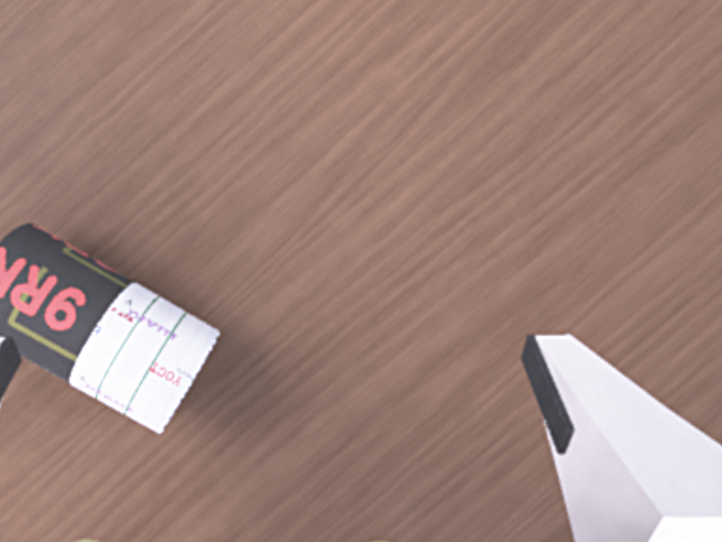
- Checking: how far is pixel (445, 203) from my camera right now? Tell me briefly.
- 7.6 inches from the camera.
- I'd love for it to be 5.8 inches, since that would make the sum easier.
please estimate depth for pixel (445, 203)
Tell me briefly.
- Depth: 7.6 inches.
